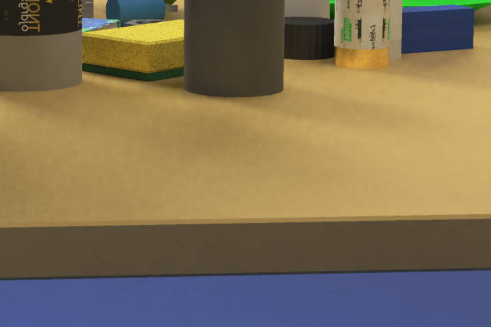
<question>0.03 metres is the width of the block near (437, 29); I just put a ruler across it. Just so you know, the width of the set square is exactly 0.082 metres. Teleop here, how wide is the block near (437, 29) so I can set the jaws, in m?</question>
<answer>0.03 metres</answer>
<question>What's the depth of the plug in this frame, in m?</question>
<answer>About 1.36 metres</answer>
